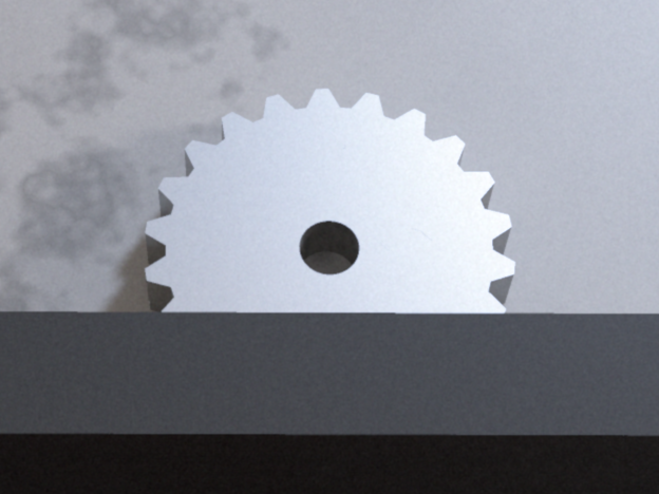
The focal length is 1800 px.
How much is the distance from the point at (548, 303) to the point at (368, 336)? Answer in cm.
Around 14 cm
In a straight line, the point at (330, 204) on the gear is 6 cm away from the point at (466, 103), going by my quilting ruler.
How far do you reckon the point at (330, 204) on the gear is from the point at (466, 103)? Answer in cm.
6 cm
